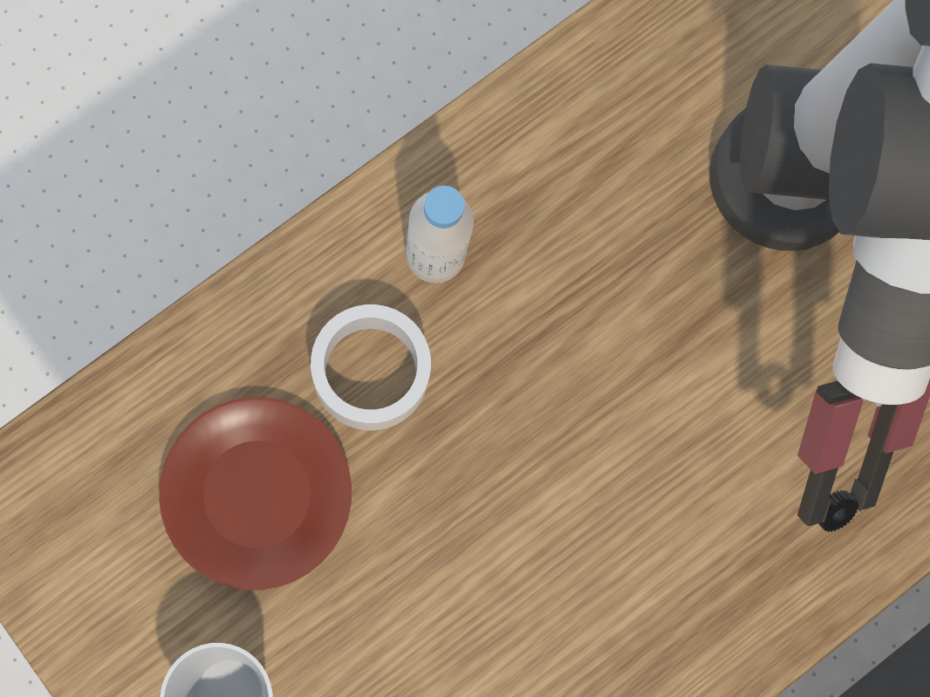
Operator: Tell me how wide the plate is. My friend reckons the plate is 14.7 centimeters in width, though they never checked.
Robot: 15.7 centimeters.
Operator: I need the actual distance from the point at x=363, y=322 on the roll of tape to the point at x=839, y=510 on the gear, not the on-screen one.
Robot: 40.4 centimeters.
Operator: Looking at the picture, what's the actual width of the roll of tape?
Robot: 9.7 centimeters.
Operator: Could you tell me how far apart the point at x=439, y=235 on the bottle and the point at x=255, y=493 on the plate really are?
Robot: 26.9 centimeters.
